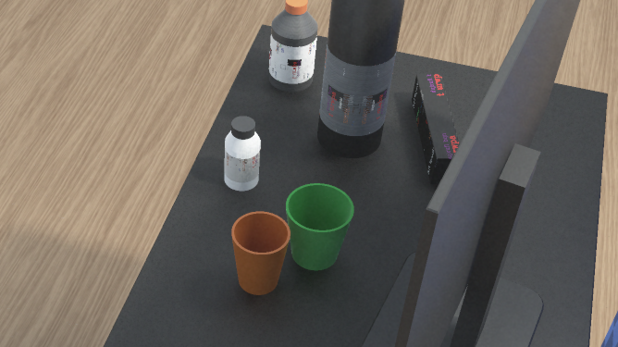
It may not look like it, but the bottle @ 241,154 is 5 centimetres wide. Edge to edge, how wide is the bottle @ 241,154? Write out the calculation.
Real size = 5.0 cm (given)
There's nothing to calculate: the width is 5.0 cm.
